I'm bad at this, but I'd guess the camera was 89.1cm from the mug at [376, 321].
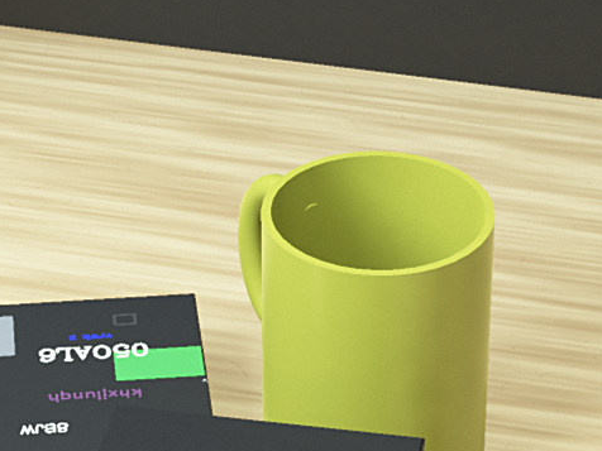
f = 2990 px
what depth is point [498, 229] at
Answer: 118.3cm
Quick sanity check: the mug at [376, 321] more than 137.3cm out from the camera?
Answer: no
